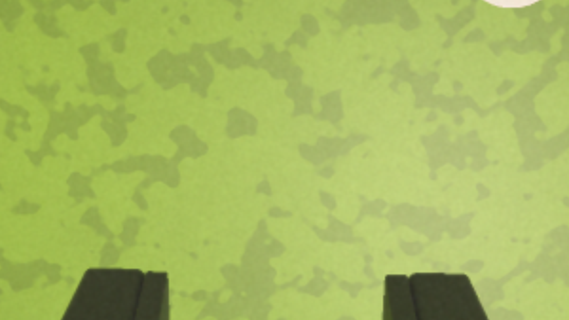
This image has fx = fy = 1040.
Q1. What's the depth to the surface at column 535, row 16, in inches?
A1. 8.8 inches

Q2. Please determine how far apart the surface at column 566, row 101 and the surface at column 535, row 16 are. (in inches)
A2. 0.8 inches

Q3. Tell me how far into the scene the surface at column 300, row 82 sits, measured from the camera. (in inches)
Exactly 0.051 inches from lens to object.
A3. Roughly 9 inches. The 0.051 inches figure must have the wrong number or unit.

